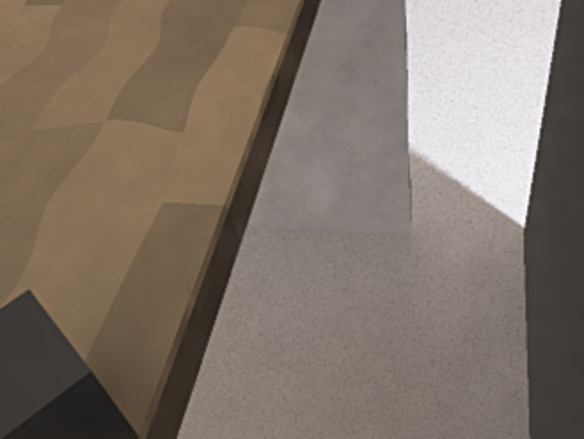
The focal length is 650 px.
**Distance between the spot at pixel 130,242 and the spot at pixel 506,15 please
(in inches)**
69 in

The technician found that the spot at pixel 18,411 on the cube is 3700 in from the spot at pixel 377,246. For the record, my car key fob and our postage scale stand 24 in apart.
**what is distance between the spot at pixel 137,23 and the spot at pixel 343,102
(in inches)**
28 in

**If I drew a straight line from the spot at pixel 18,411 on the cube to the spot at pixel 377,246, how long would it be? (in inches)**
I think there's been a mix-up: it looks like 46 in, not 3700 in.

